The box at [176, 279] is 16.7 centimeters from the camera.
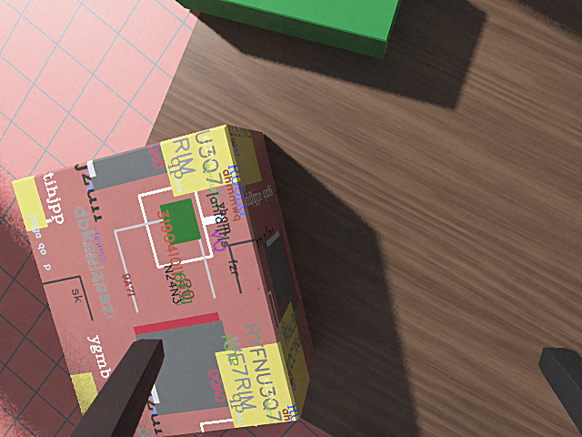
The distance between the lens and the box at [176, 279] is 16.7 centimeters.
